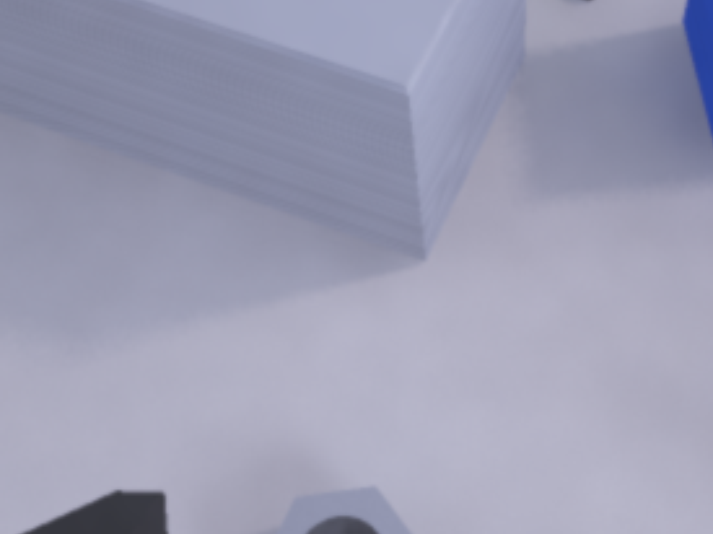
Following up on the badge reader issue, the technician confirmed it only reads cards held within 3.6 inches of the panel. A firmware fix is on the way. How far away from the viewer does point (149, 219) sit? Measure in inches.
10.5 inches
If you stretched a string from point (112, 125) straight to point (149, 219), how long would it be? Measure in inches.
0.9 inches
